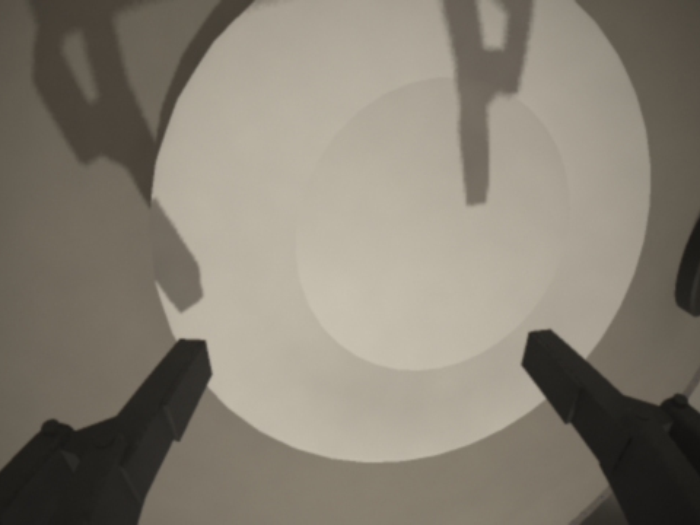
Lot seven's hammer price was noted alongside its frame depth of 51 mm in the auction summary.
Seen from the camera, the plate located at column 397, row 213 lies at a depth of 132 mm.
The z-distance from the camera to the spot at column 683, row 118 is 152 mm.
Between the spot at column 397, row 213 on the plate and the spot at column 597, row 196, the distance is 101 mm.
